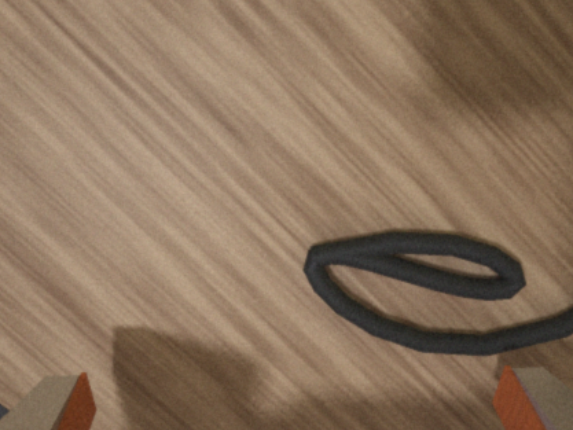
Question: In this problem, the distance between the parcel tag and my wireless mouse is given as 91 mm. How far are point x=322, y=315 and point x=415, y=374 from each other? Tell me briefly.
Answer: About 31 mm apart.

